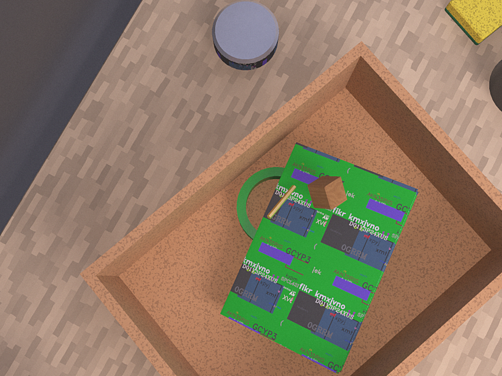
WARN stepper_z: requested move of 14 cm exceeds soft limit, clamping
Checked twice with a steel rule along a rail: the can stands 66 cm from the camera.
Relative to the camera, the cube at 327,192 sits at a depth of 57 cm.
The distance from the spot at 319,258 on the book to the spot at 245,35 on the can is 25 cm.
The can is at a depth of 66 cm.
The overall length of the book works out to 19 cm.
